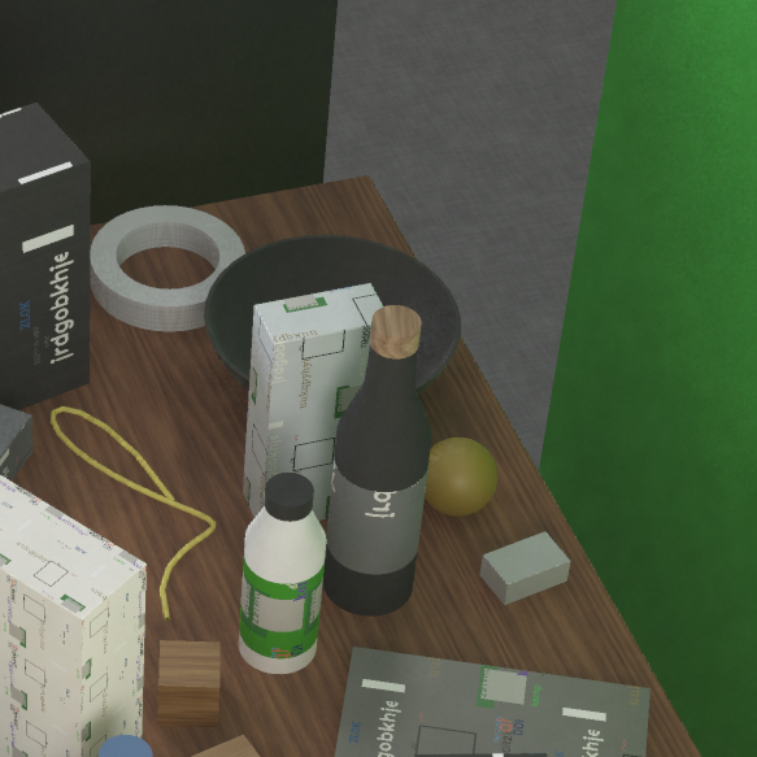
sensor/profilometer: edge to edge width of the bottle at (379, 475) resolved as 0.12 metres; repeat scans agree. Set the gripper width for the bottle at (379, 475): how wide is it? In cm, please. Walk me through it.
Physical span: about 12.0 cm, as given
There's nothing to calculate: the width is 12.0 cm.
